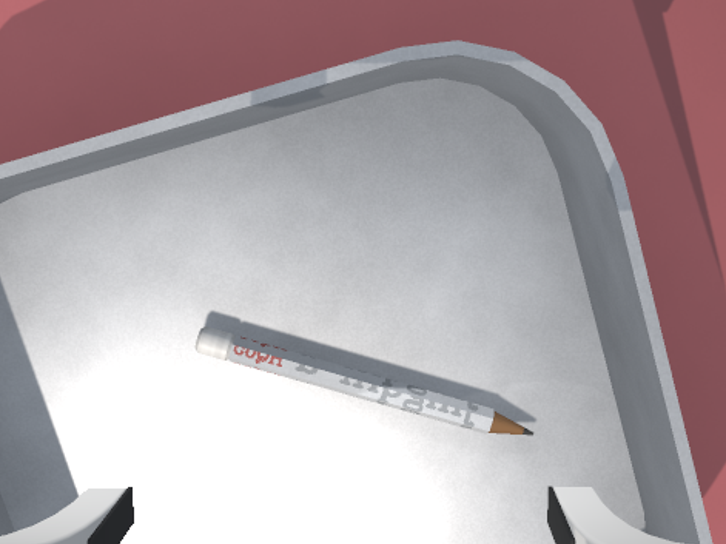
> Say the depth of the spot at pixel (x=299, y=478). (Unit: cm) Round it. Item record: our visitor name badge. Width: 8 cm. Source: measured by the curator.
27 cm.
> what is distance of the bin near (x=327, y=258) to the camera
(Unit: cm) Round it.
26 cm.
